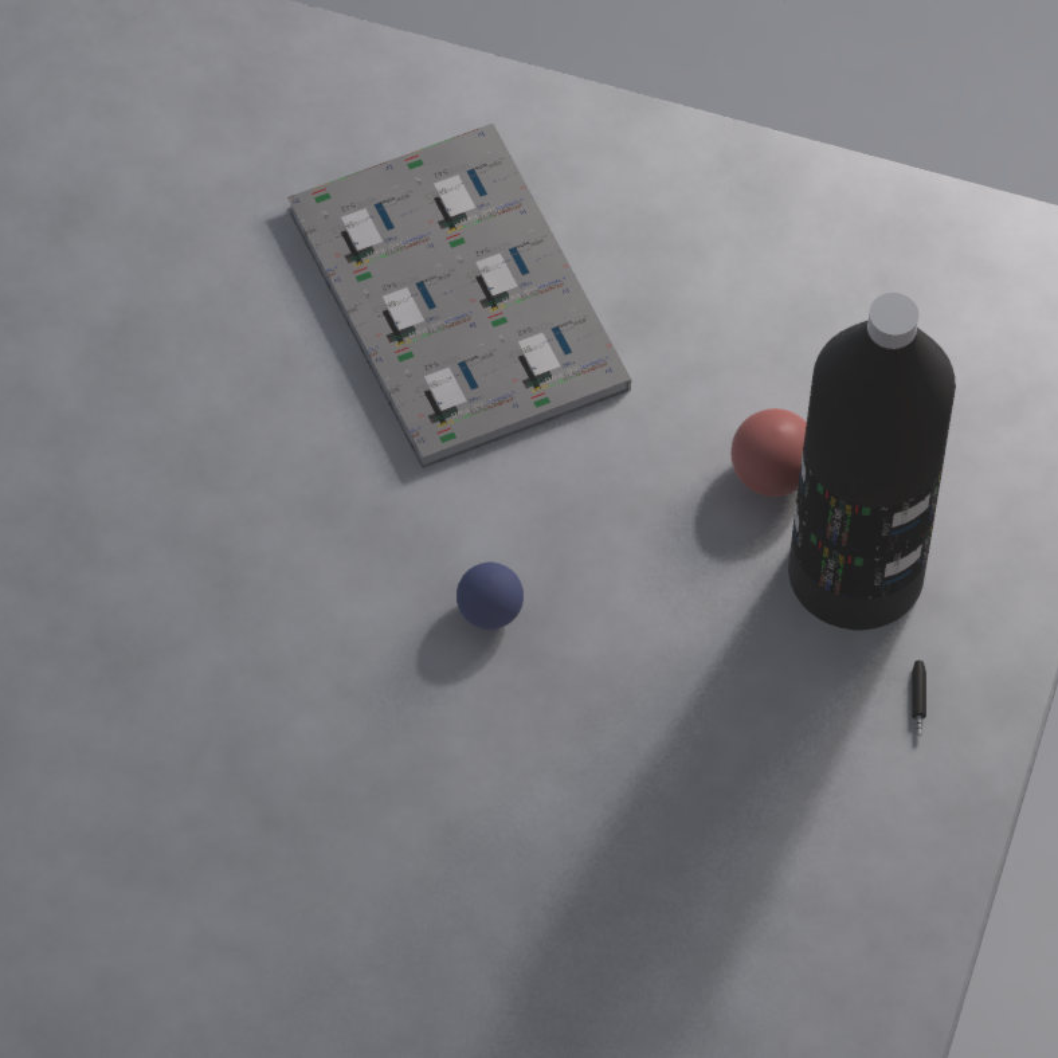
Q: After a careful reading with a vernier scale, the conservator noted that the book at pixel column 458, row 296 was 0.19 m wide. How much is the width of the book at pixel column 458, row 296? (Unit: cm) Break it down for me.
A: True size = 19.0 cm, as given
No estimate is needed, so the answer is 19.0 cm.
